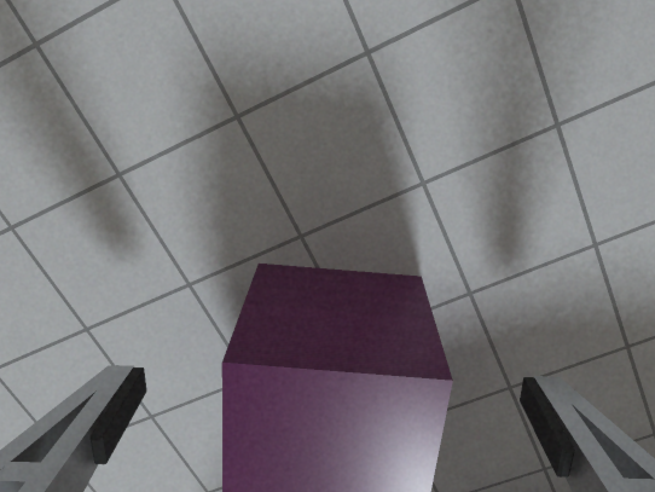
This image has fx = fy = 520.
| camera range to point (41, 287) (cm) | 11.4 |
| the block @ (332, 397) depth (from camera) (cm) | 8 |
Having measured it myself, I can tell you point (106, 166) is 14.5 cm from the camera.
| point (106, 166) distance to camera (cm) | 14.5 |
